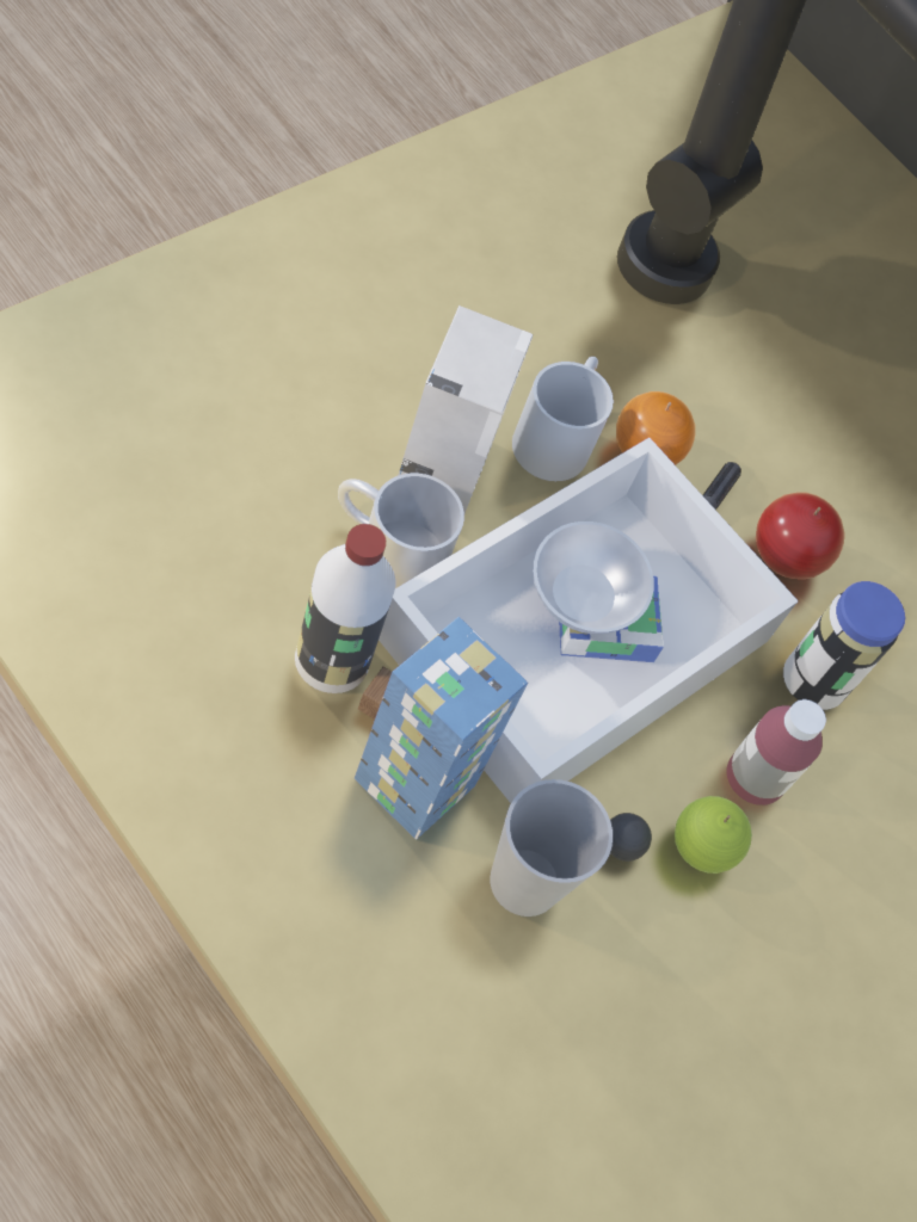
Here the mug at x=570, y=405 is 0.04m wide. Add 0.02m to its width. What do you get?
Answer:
That would be 0.06m.
